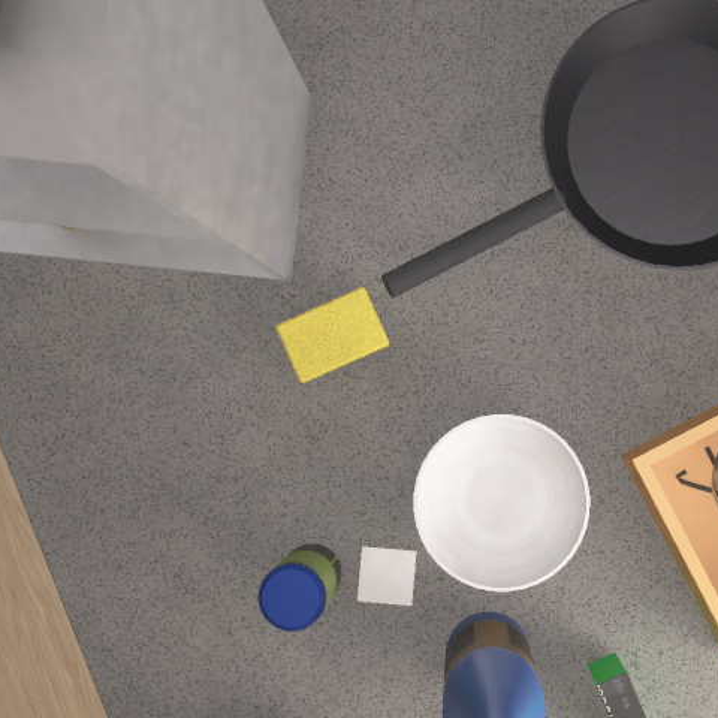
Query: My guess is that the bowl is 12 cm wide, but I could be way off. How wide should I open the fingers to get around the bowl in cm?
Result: 15.1 cm.
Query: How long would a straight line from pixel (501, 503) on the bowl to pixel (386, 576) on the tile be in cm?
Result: 12.1 cm.
